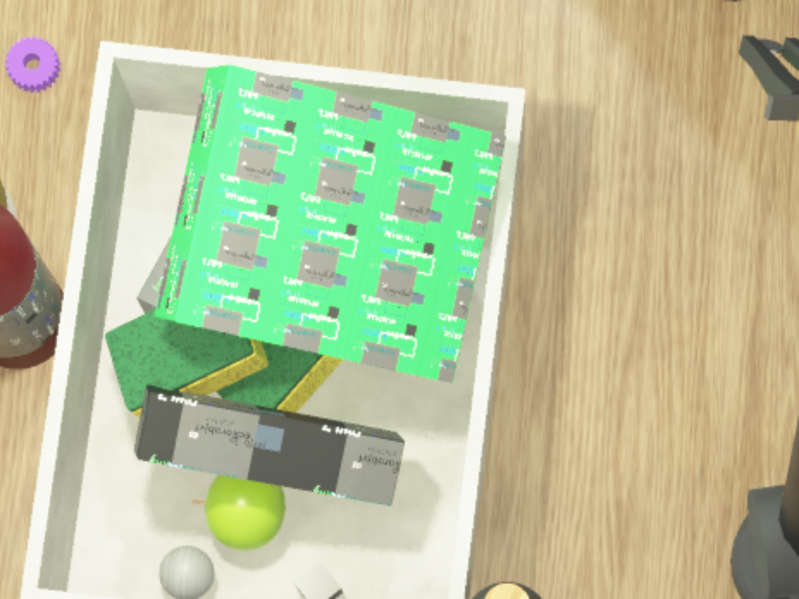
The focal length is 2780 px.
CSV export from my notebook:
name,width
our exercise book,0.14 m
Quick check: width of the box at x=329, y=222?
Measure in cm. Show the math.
Depth: about 188.1 cm
Edge pixels: (182, 188), (479, 254)
Size in the image = sqrt((479 - 182)^2 + (254 - 188)^2) = 304 px
Actual size = depth * size in the image / focal length = 188.1 * 304 / 2780 = 20.6 cm
